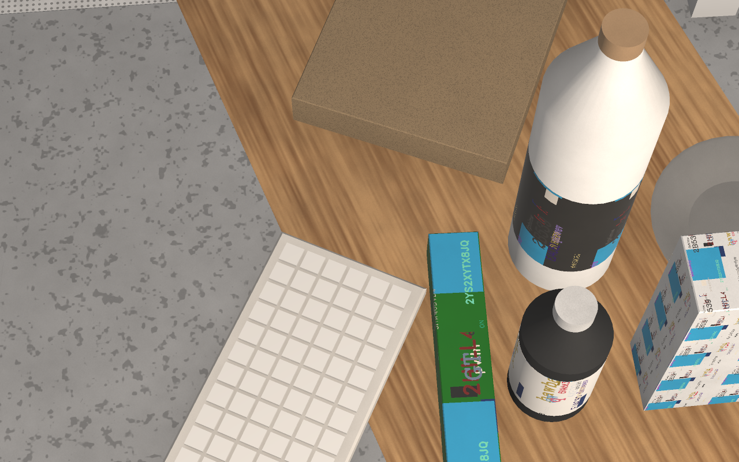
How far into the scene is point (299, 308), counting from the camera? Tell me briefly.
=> Point (299, 308) sits 1.091 meters from the camera.
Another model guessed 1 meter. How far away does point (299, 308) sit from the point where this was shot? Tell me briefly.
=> The distance between the lens and point (299, 308) is 1.091 meters.
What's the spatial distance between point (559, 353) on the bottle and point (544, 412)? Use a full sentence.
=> A string stretched from point (559, 353) on the bottle to point (544, 412) would measure 0.098 meters.
